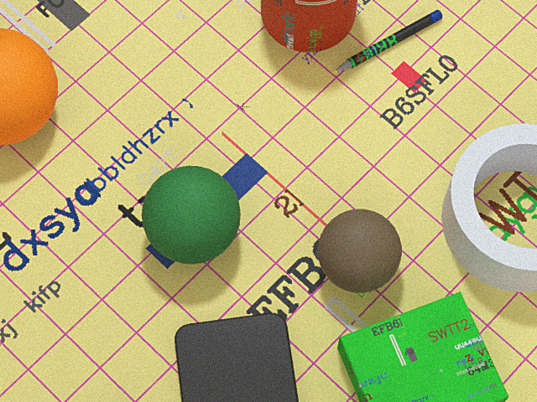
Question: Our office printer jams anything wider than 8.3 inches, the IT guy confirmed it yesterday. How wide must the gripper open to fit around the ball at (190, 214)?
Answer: around 2.6 inches

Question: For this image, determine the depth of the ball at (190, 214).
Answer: around 31.9 inches

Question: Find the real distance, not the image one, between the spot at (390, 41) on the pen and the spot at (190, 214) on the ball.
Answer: around 8.7 inches

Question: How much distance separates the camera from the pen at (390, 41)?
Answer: around 36.3 inches

